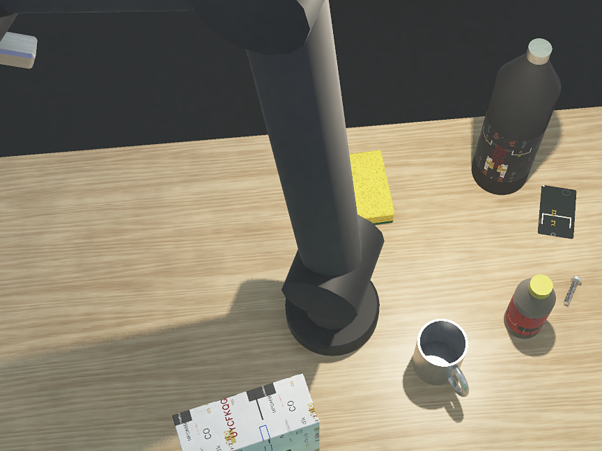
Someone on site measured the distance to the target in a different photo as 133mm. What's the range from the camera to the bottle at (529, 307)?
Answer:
1276mm
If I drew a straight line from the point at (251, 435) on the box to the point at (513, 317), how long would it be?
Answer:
436mm
